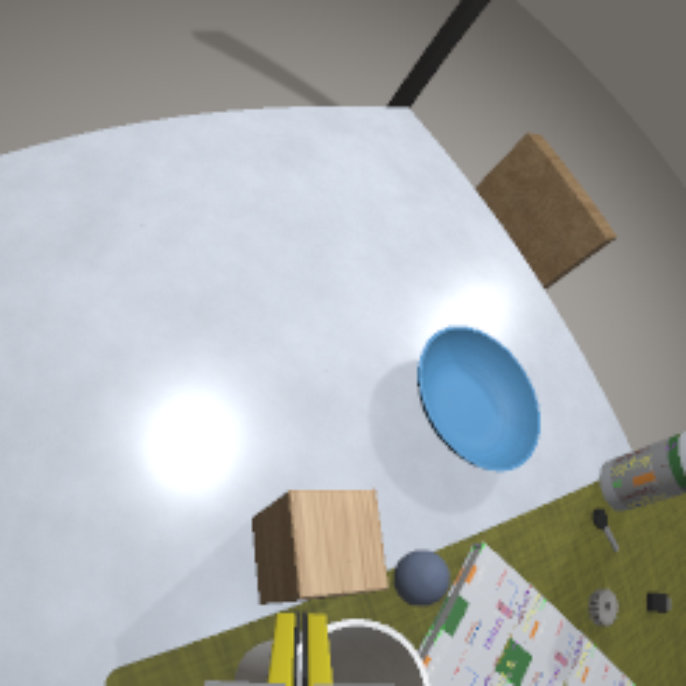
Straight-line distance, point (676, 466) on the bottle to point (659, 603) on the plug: 17 centimetres.
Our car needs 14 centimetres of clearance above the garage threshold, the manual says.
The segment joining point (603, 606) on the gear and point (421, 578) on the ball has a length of 23 centimetres.
